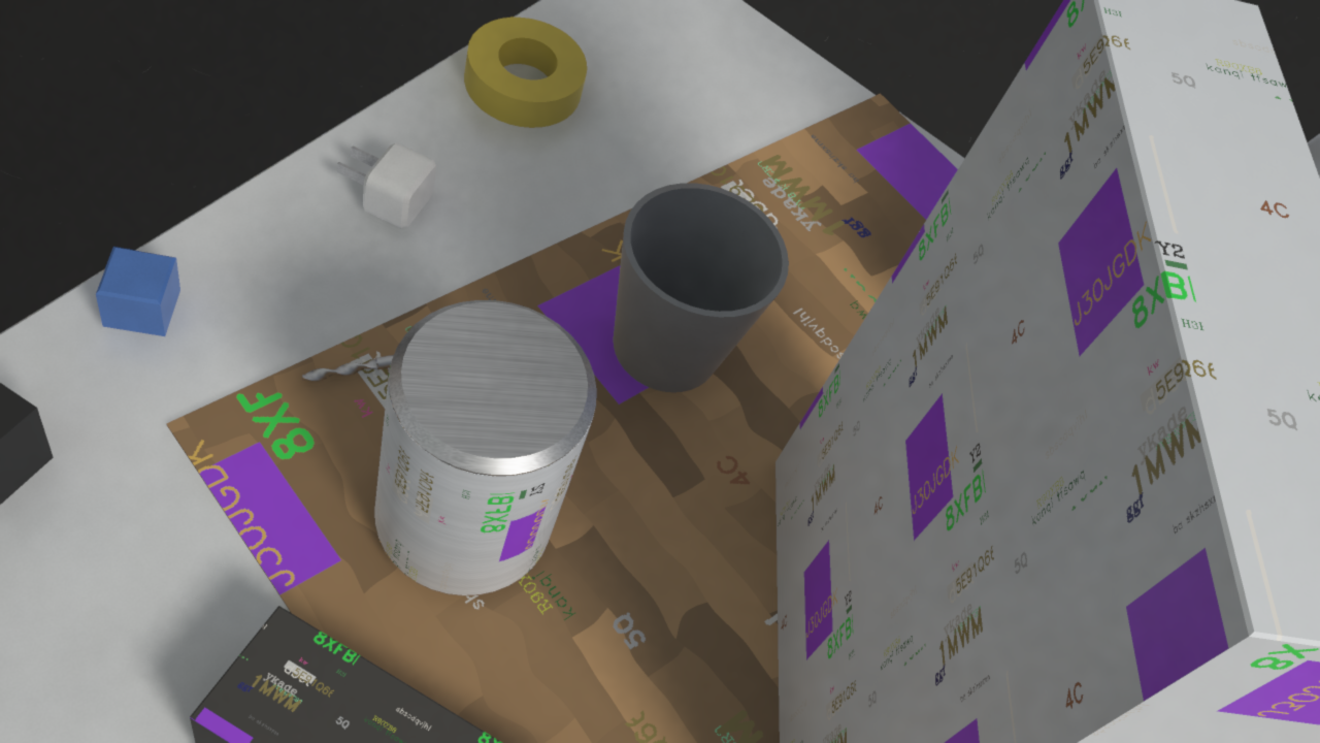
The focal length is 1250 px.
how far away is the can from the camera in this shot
424 millimeters
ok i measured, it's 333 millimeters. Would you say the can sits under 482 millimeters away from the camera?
yes
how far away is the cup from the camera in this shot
468 millimeters
